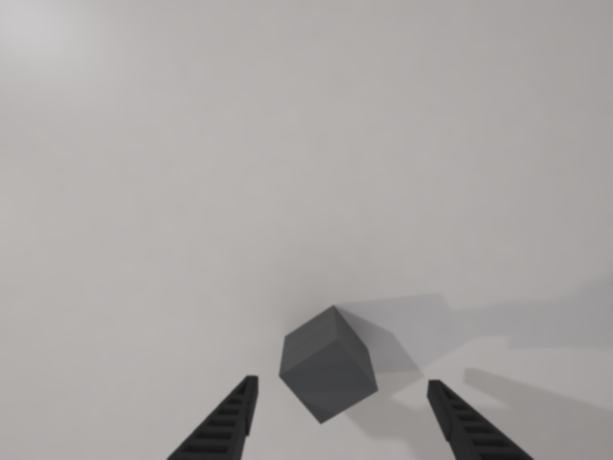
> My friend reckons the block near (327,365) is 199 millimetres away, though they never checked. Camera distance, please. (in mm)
150 millimetres
